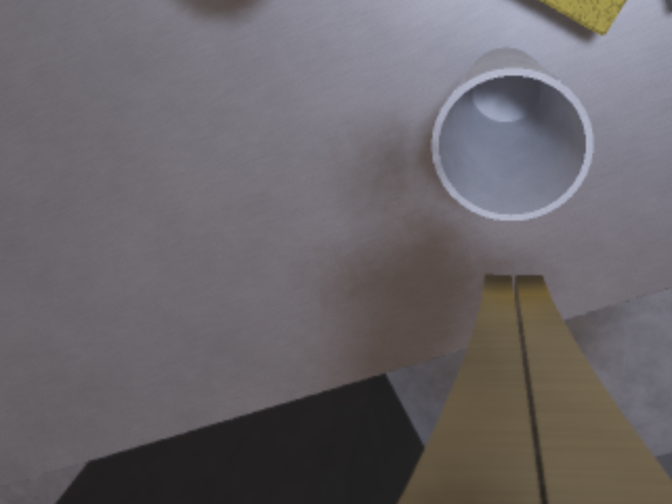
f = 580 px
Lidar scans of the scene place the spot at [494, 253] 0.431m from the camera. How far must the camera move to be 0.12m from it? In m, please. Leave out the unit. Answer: 0.311
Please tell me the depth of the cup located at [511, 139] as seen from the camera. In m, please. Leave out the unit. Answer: 0.349
